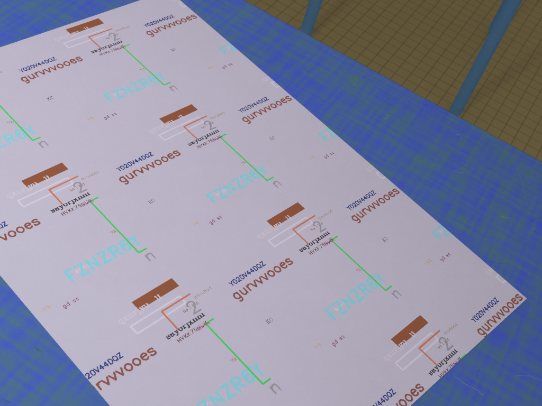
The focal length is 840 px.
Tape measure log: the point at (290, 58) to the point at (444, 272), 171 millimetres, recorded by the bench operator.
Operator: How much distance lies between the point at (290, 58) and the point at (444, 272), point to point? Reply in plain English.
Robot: You said it's 171 millimetres.
